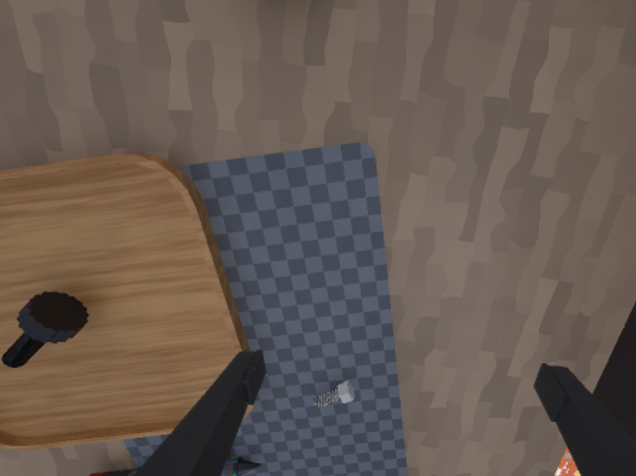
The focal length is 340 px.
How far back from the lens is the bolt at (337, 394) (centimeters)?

22.2 centimeters

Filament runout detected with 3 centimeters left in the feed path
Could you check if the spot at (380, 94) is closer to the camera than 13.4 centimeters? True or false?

false

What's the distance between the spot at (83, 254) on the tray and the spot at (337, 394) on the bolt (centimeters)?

17.7 centimeters

